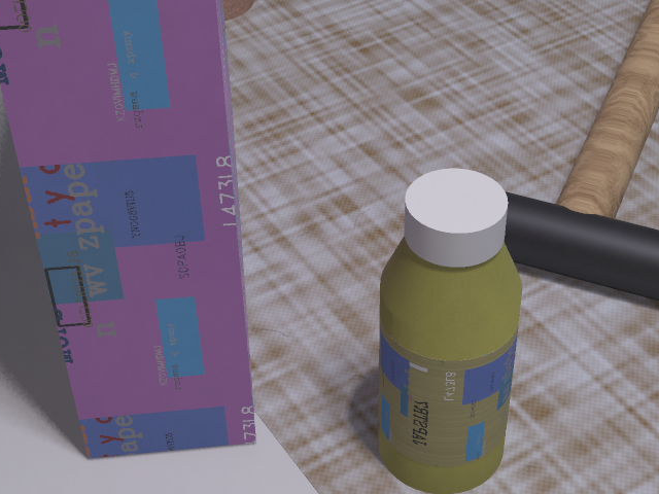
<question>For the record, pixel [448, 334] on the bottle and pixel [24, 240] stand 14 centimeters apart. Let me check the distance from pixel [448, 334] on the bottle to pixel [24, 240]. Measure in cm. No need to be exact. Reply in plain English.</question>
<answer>That's given as 14 centimeters.</answer>
